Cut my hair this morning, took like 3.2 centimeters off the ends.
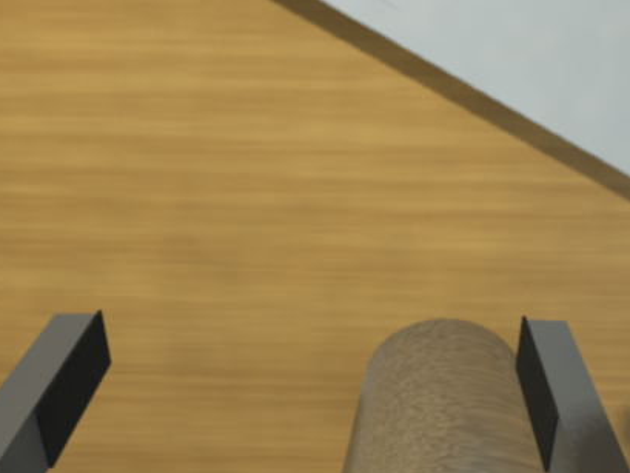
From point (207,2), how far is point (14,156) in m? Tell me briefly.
Just about 0.083 meters.
